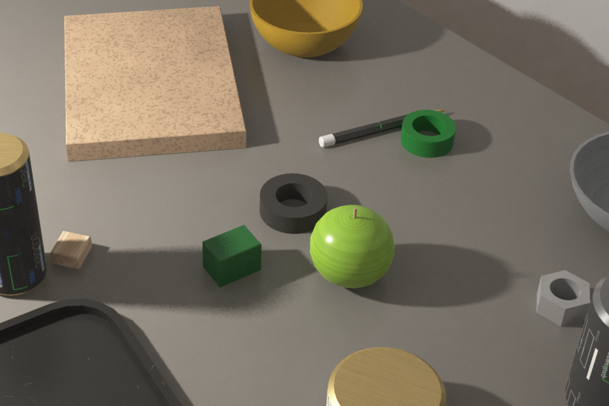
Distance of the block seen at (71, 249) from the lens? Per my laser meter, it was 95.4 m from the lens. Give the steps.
95.4 m can't be right, so I'll go by the picture.
Actual span: about 2.9 cm
Opposite edges: (54, 246), (88, 253)
Span in the image = sqrt((88 - 54)^2 + (253 - 246)^2) = 35 px
Focal length: about 1130 px
Depth = focal length * actual span / span in the image = 1130 * 2.9 / 35 = 93.6 cm
